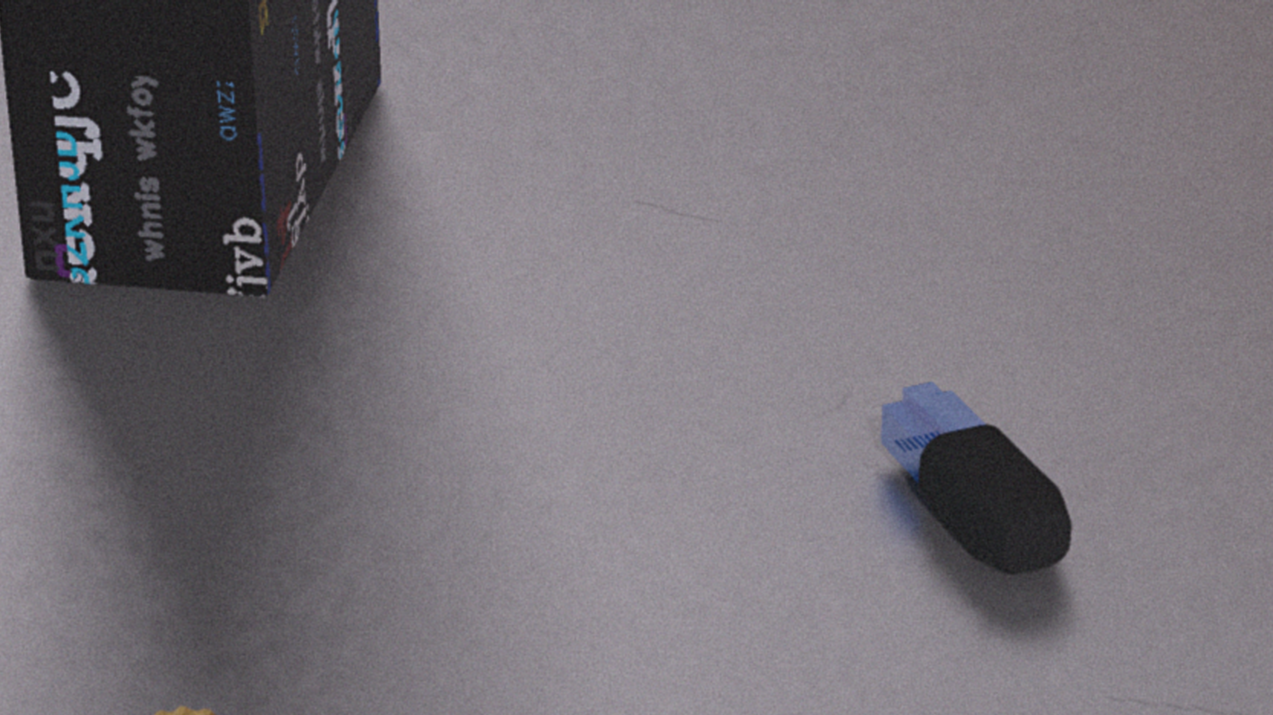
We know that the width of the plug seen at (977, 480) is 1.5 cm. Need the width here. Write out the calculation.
Actual size ≈ 1.5 cm, as given
Answer: 1.5 cm
